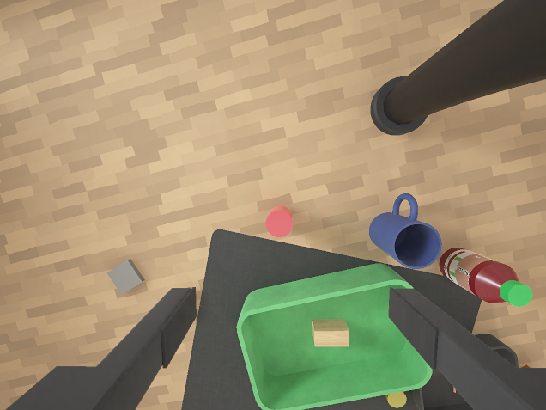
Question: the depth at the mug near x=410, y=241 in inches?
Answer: Roughly 16.7 inches.

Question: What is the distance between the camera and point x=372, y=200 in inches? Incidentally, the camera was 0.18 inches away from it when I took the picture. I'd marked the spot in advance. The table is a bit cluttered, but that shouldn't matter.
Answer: Roughly 17.5 inches. The 0.18 inches figure must have the wrong number or unit.

